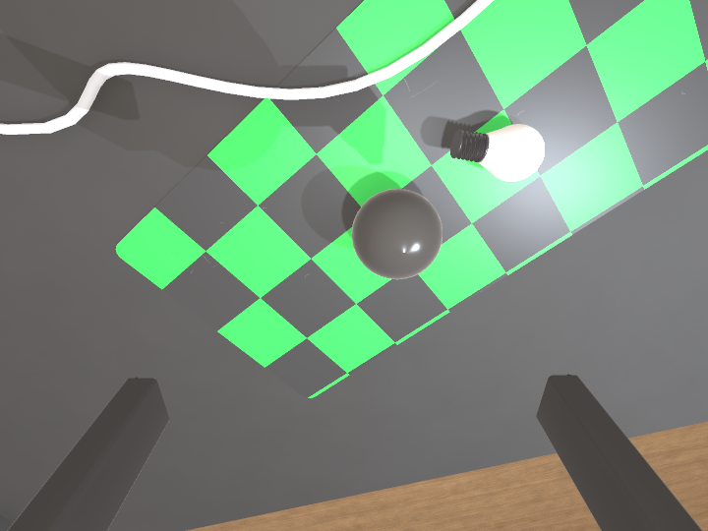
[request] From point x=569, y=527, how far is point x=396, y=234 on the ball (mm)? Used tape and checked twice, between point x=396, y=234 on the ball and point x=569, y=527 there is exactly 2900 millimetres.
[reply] 2900 millimetres, as you mentioned.
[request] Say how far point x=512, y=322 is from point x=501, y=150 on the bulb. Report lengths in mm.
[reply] I get 190 millimetres.
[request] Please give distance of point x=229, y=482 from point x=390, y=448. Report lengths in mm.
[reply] Straight line: 220 millimetres.
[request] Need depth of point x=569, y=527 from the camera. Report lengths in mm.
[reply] The camera is 2206 millimetres from point x=569, y=527.
